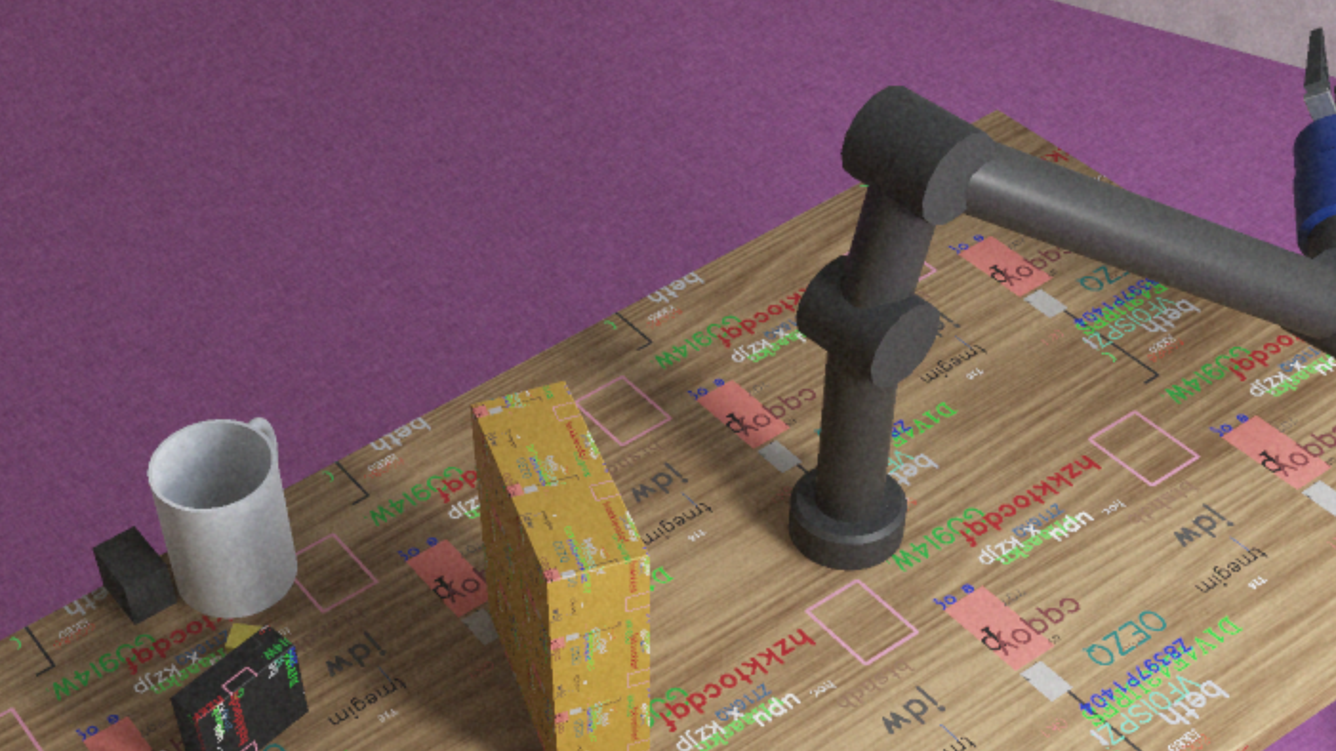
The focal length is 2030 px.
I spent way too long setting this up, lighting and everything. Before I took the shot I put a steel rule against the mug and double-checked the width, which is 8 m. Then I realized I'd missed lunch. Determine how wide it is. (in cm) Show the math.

8 m can't be right, so I'll go by the picture.
Depth ~ 139.6 cm
Endpoints: (163, 529), (285, 508)
Apparent size = sqrt((285 - 163)**2 + (529 - 508)**2) = 124 px
Real size = depth * apparent size / focal length = 139.6 * 124 / 2030 = 8.5 cm
